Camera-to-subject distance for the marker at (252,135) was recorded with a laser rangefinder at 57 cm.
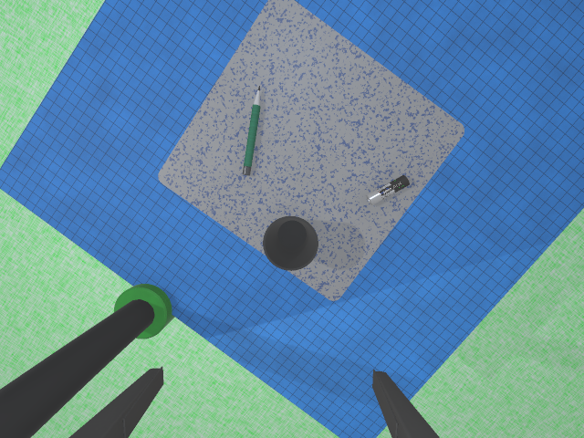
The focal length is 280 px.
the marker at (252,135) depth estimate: 57 cm
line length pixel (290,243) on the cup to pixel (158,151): 35 cm
